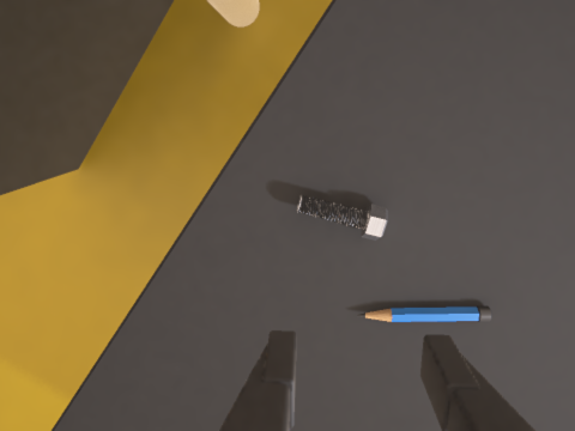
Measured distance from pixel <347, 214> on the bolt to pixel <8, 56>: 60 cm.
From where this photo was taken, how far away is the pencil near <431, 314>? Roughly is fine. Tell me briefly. The camera is 29 cm from the pencil near <431, 314>.
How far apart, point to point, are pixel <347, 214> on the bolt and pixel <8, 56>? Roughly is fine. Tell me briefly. 60 cm
